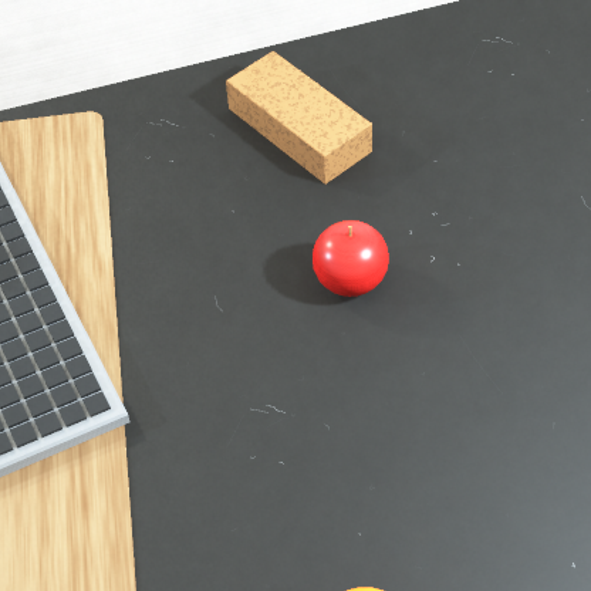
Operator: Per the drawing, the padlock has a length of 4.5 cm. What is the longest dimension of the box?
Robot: 13.2 cm
